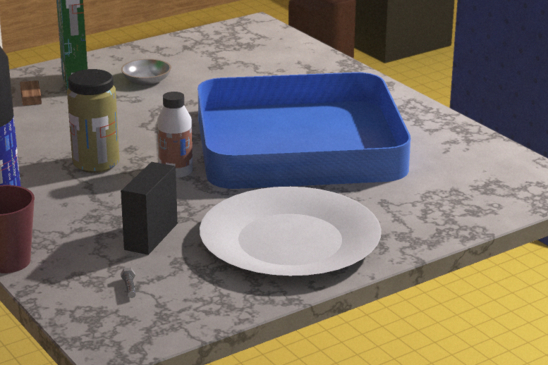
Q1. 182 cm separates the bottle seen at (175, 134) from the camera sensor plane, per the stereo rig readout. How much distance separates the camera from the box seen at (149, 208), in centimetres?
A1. 163 cm

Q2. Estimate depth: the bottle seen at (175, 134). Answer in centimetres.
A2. 182 cm

